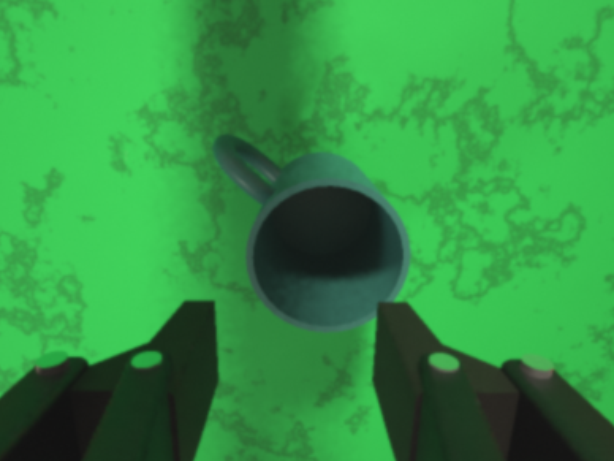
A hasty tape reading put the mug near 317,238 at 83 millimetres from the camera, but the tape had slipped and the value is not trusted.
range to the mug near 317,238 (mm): 265
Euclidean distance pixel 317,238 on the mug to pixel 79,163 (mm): 159
